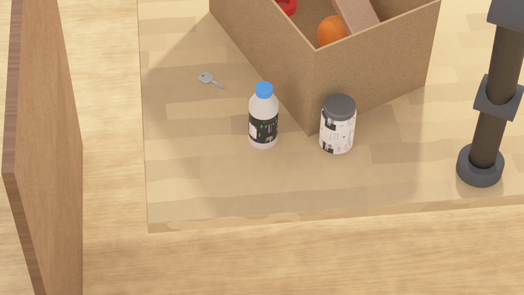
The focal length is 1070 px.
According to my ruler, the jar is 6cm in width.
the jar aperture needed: 6cm
